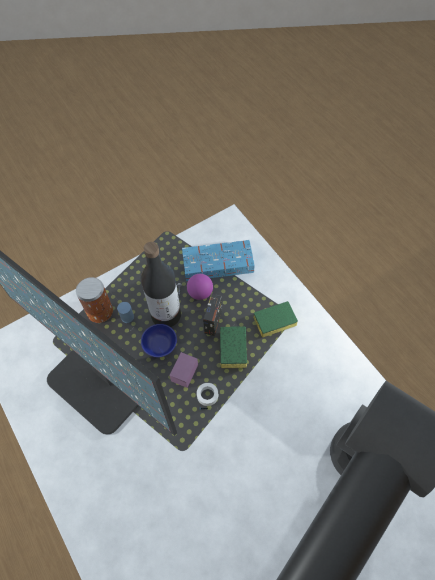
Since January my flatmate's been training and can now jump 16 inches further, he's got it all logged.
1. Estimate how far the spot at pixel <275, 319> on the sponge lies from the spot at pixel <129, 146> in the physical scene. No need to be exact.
~75 inches
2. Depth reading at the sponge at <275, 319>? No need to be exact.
~51 inches
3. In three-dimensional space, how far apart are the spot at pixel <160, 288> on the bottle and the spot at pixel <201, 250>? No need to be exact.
~11 inches
